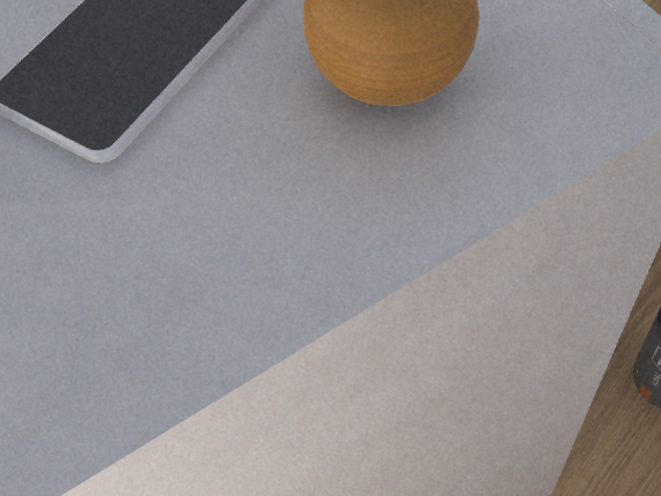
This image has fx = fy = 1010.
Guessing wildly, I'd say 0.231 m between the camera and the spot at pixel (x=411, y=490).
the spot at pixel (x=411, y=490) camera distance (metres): 0.639
